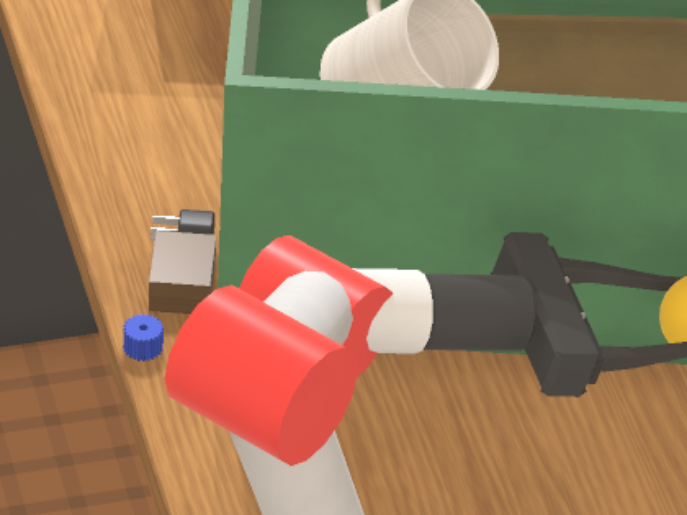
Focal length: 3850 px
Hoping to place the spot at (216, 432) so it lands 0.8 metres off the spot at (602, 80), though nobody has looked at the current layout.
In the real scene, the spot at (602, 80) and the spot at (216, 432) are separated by 0.5 metres, point to point.
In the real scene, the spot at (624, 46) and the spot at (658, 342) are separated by 0.3 metres, point to point.
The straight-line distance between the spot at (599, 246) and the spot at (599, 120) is 0.1 metres.
